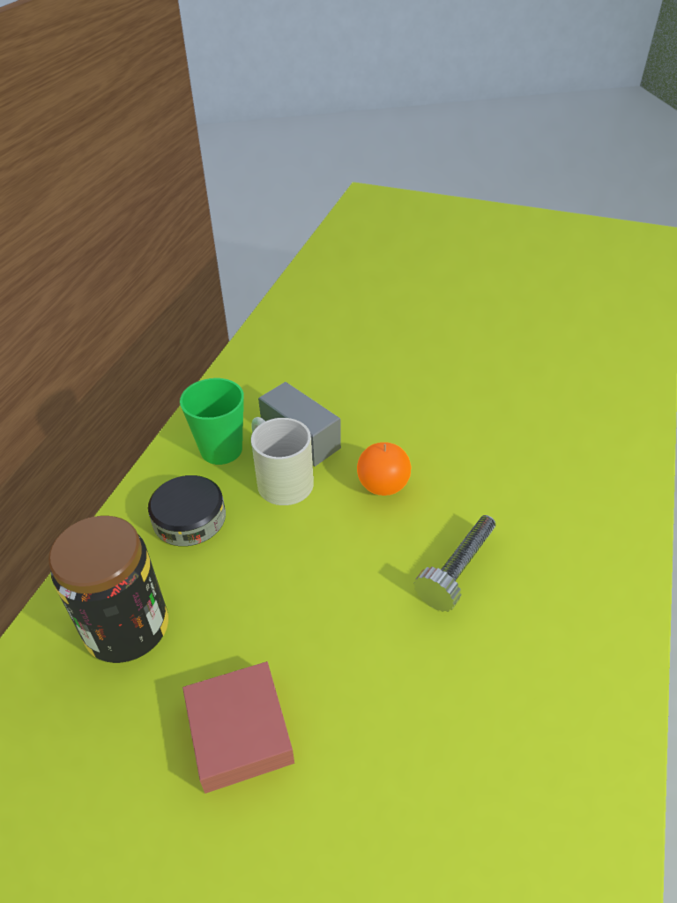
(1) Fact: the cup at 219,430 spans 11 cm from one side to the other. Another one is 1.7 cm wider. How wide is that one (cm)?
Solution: 12.7 cm
